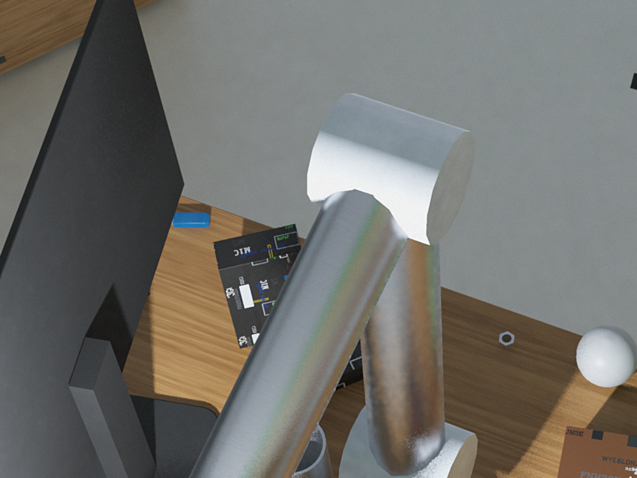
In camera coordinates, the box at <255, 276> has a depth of 2.2 m.
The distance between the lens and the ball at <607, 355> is 2.2 m.
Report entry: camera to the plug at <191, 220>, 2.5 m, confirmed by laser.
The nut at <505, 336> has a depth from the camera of 2.4 m.
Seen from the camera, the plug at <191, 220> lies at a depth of 2.5 m.
